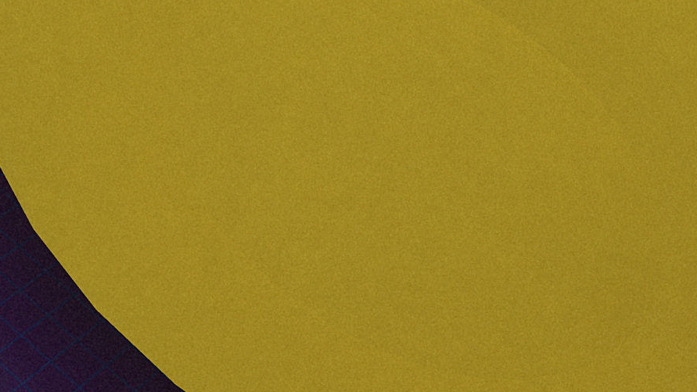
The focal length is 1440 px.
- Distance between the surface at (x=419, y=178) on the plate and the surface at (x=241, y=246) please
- roughly 2.5 in
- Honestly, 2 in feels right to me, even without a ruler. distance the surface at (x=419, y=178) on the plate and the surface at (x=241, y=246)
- roughly 2.5 in
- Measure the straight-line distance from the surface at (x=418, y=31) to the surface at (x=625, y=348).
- roughly 4.5 in
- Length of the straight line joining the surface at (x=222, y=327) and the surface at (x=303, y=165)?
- roughly 2.7 in
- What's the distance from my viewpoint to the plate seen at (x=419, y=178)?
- roughly 15.1 in
